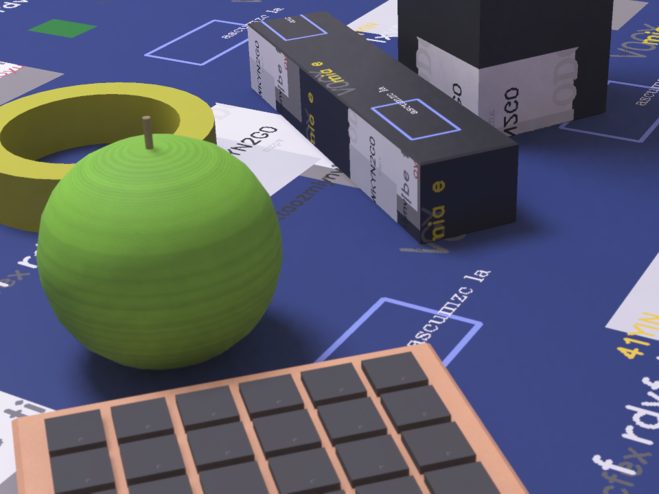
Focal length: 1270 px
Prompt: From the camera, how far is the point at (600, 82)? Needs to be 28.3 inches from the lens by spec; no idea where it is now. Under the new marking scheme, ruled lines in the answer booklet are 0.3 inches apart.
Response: 23 inches

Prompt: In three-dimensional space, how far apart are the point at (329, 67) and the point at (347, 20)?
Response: 6.9 inches

